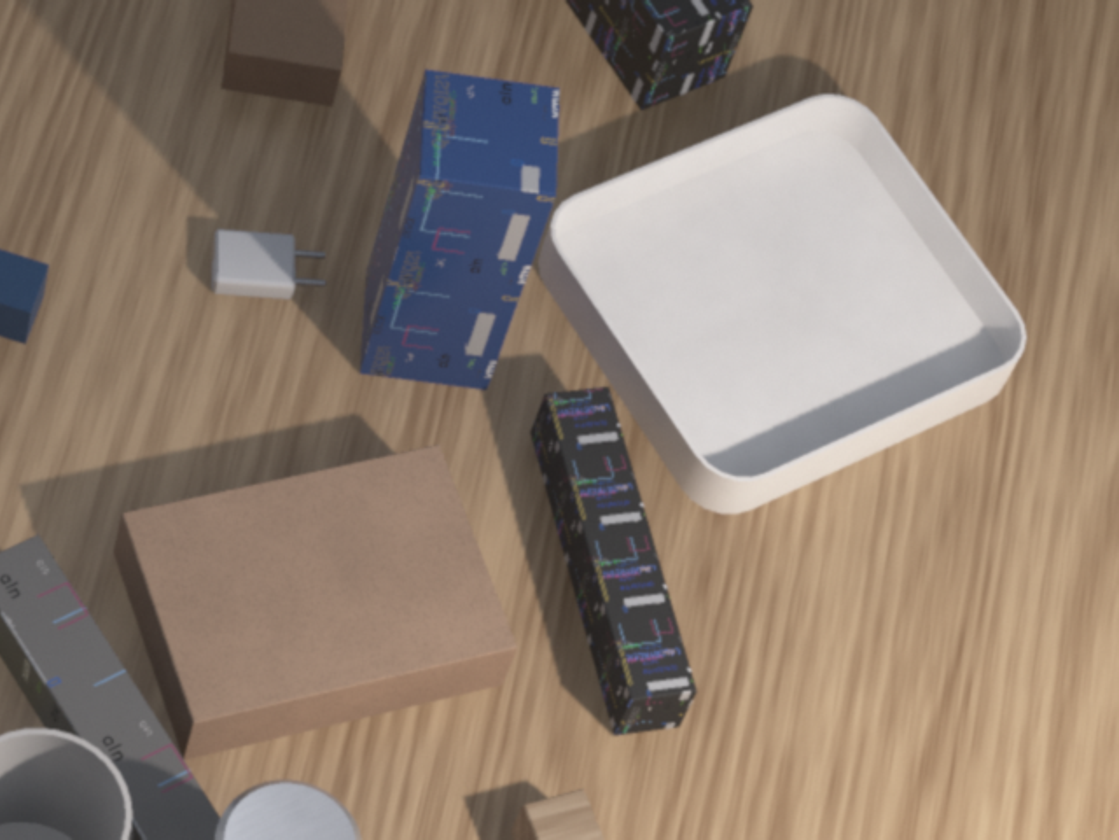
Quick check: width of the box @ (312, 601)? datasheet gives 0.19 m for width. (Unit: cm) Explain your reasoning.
Physical span ≈ 19.0 cm (as stated)
Answer: 19.0 cm
